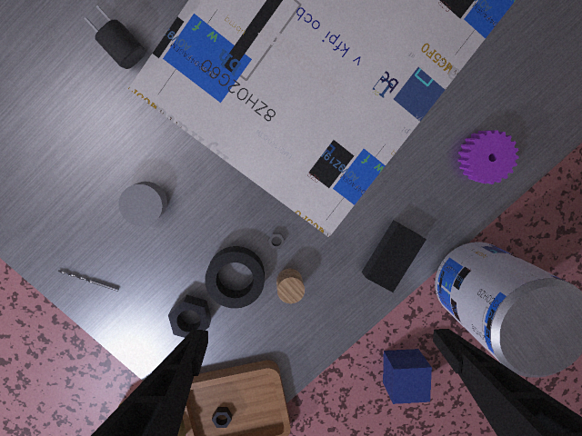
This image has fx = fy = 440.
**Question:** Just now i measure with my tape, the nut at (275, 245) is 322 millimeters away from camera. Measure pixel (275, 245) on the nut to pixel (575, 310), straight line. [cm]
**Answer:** Around 18.8 centimetres

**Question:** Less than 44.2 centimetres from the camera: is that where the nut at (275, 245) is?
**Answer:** Yes

